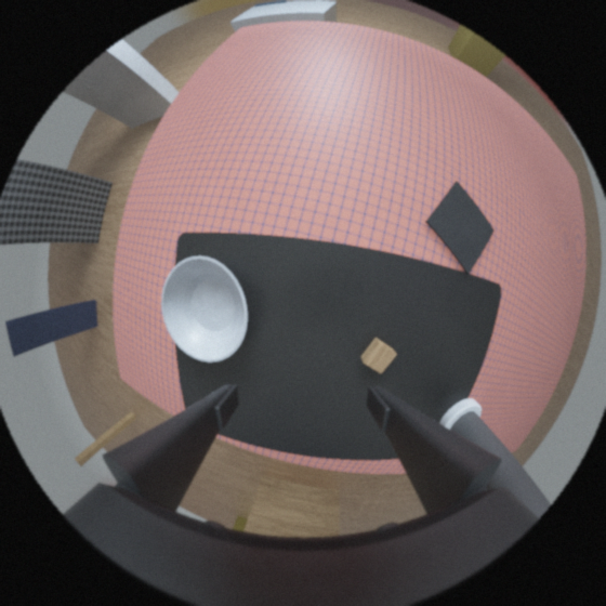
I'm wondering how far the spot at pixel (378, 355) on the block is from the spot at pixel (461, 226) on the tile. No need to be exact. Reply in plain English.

Straight-line distance, the spot at pixel (461, 226) on the tile to the spot at pixel (378, 355) on the block: 0.21m.

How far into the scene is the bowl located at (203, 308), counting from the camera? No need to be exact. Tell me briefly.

The depth of the bowl located at (203, 308) is 0.25m.

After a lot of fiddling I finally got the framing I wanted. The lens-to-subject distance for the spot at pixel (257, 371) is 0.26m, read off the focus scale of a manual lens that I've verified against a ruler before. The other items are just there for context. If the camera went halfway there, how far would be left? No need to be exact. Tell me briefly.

It works out to 0.13m.

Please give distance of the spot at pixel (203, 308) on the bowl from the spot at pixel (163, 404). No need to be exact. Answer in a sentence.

The segment joining the spot at pixel (203, 308) on the bowl and the spot at pixel (163, 404) has a length of 0.26m.

